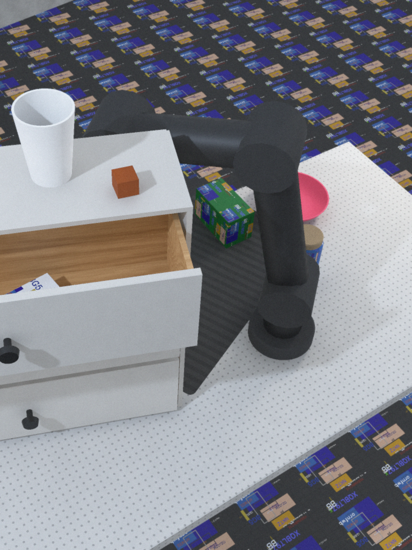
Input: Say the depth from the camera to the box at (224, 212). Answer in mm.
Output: 1663 millimetres
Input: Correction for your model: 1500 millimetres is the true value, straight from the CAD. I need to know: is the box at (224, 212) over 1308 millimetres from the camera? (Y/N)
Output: Y
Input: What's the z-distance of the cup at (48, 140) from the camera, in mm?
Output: 912 millimetres
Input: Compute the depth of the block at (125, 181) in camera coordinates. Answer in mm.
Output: 952 millimetres
